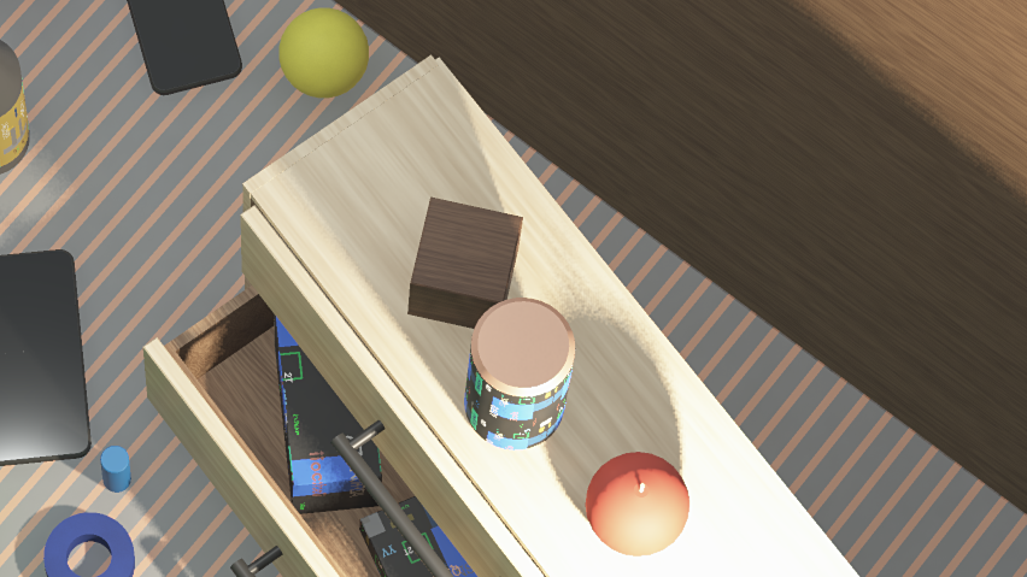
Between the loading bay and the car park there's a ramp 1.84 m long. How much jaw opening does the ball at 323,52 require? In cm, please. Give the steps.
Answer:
Distance from the camera ≈ 323.5 cm
Opposite edges: (292, 21), (355, 84)
Size in the image = √((355 - 292)² + (84 - 21)²) = 89 px
Focal length ≈ 4420 px
Physical size = distance from the camera × size in the image / focal length = 323.5 × 89 / 4420 = 6.5 cm
